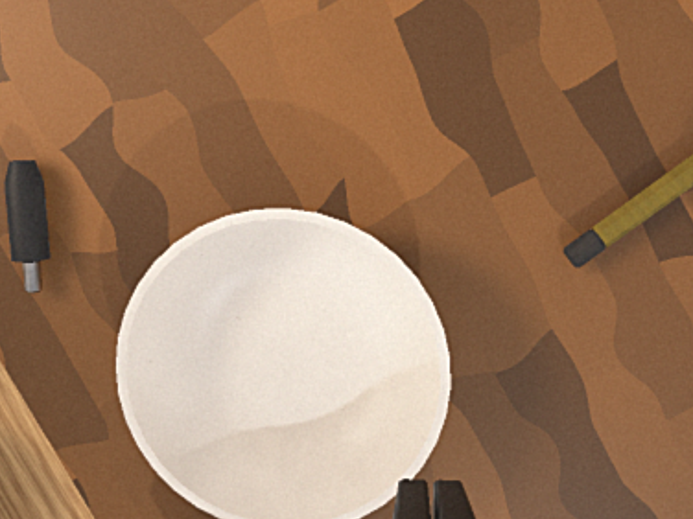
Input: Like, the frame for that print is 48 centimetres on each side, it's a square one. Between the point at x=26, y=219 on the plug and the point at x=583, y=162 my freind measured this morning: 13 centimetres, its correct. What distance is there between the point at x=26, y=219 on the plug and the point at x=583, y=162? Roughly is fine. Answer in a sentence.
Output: I get 13 centimetres.
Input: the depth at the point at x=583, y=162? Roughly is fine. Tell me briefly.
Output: Depth: 19 centimetres.
